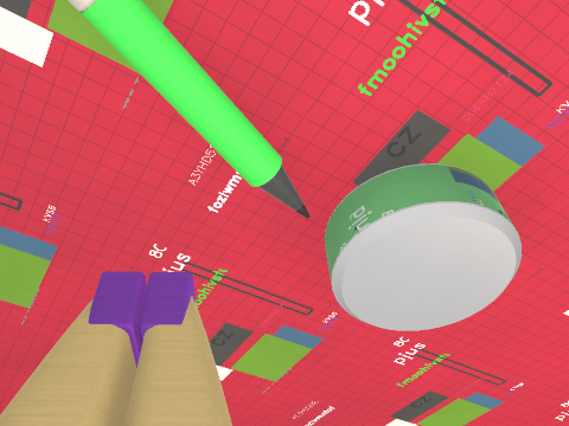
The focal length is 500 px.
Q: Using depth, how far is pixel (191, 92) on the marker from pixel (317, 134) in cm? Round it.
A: Around 6 centimeters
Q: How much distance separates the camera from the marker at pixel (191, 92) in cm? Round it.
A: Around 18 centimeters
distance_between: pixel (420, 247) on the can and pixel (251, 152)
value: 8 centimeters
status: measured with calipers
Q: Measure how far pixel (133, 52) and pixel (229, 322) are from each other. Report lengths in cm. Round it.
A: Around 17 centimeters
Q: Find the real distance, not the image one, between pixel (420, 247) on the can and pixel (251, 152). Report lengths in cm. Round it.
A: 8 centimeters
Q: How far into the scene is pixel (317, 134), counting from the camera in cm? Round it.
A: Around 21 centimeters
